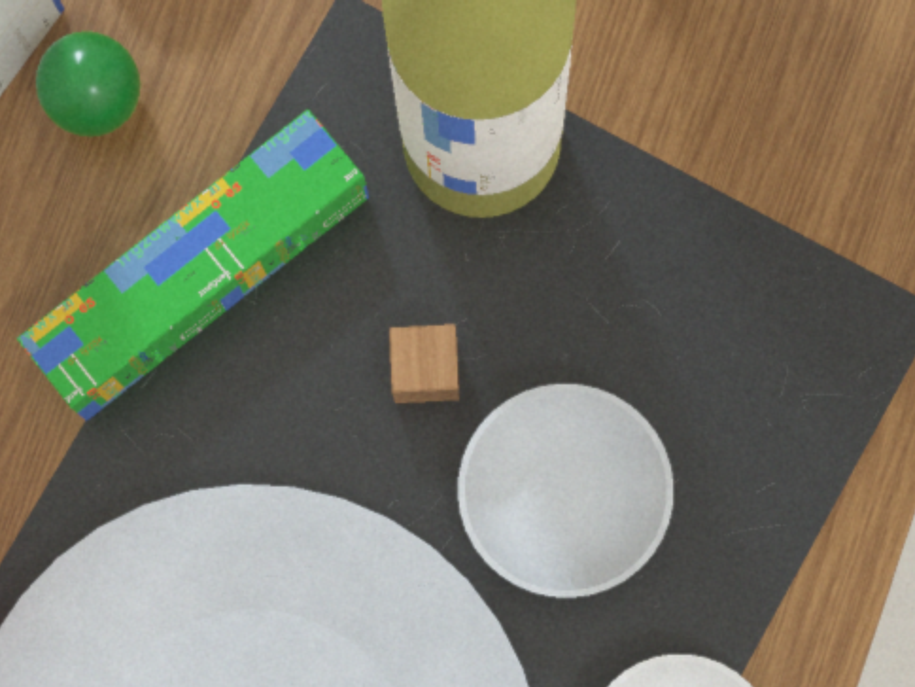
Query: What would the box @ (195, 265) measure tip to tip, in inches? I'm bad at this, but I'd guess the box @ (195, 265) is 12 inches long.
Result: 6.7 inches
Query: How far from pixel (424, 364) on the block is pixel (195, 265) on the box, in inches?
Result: 4.5 inches
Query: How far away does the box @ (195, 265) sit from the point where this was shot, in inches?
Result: 36.2 inches
